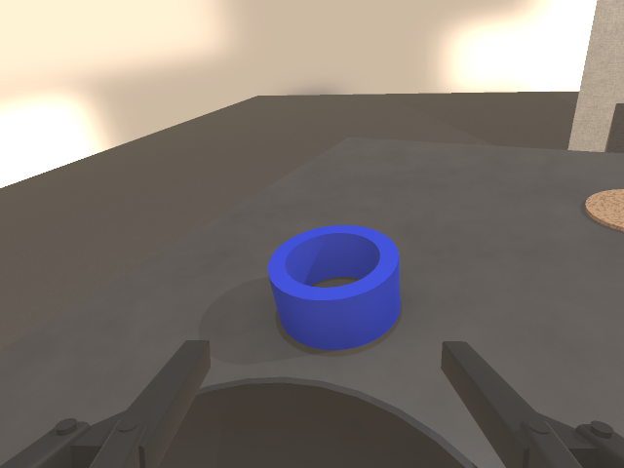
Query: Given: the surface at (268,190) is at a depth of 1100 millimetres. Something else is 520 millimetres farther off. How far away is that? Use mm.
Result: 1620 millimetres
